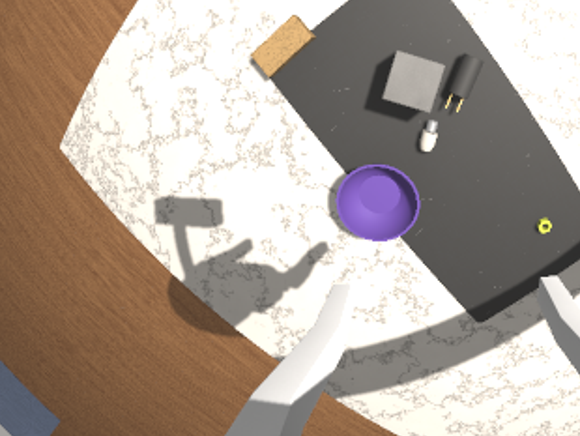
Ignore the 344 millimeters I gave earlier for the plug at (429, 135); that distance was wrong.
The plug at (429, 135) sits 403 millimeters from the camera.
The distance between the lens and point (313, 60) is 422 millimeters.
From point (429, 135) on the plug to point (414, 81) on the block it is 73 millimeters.
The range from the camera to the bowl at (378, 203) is 465 millimeters.
